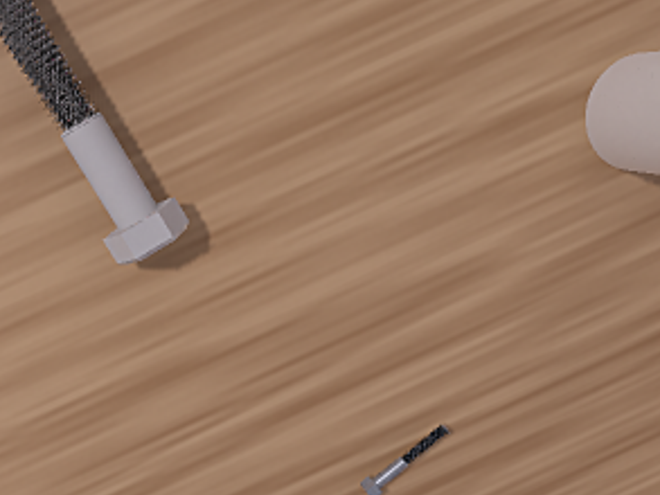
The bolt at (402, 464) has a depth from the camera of 0.267 metres.
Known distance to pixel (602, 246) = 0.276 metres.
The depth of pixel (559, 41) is 0.264 metres.
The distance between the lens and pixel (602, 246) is 0.276 metres.
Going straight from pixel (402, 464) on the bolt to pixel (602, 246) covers 0.086 metres.
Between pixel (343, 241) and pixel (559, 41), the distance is 0.079 metres.
